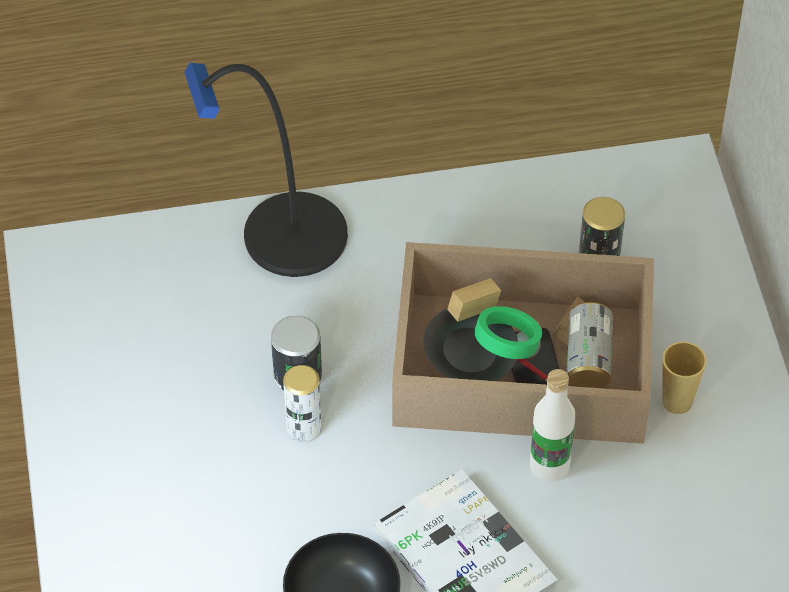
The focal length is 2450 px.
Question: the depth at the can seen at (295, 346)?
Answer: Close to 3.66 m.

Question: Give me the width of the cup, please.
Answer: That'd be about 0.06 m.

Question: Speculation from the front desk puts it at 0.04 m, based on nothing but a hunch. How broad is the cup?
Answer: That'd be about 0.06 m.

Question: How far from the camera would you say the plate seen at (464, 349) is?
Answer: The camera is 3.71 m from the plate seen at (464, 349).

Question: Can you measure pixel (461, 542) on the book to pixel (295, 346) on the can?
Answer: Looks like 0.39 m.

